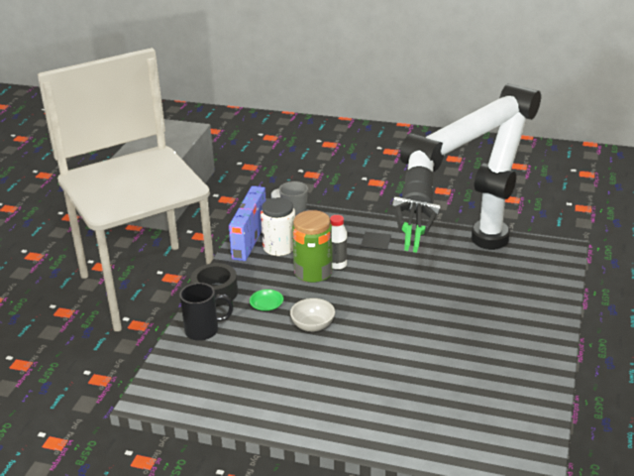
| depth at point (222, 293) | 2.09 m |
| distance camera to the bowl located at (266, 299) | 2.12 m |
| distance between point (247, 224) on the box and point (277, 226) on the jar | 0.07 m |
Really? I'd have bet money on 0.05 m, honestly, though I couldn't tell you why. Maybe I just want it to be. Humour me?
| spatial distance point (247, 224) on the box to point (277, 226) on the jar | 0.07 m |
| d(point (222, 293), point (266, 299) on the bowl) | 0.1 m |
